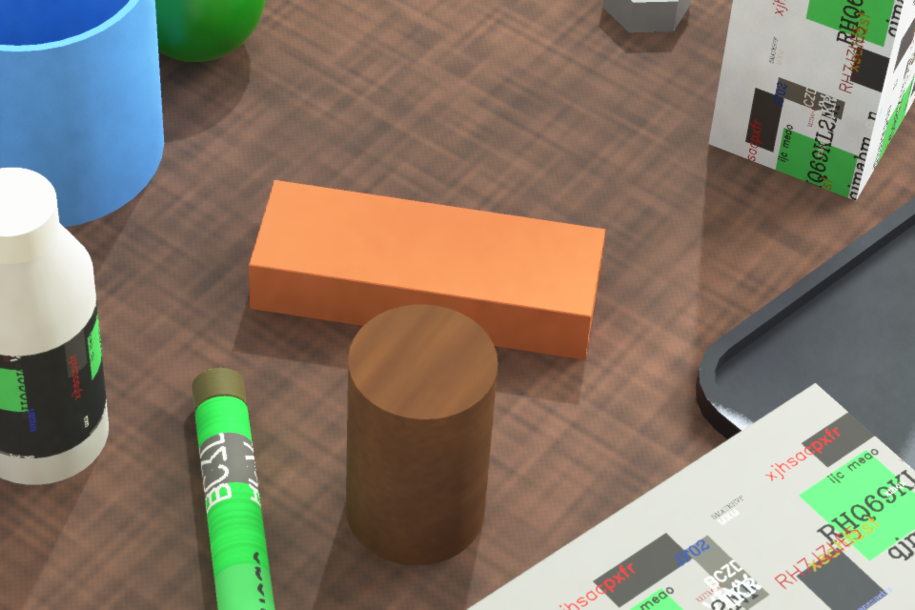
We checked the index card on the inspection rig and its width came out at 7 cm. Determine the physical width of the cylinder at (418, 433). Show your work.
Depth ≈ 80.6 cm
Edges: (347, 433), (491, 436)
Size in pixels = √((491 - 347)² + (436 - 433)²) = 144 px
Focal length ≈ 2460 px
Actual size = depth × size in pixels / focal length = 80.6 × 144 / 2460 = 4.7 cm
